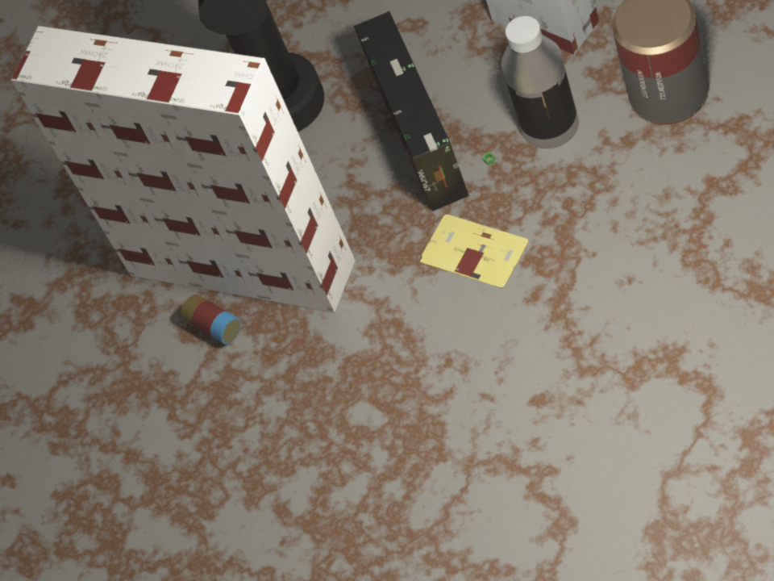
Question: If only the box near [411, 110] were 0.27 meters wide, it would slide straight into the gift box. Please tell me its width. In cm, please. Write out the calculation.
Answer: Depth ≈ 198.7 cm
Edges: (392, 119), (431, 102)
Size in pixels = √((431 − 392)² + (119 − 102)²) = 43 px
Focal length ≈ 2240 px
Real size = depth × size in pixels / focal length = 198.7 × 43 / 2240 = 3.8 cm
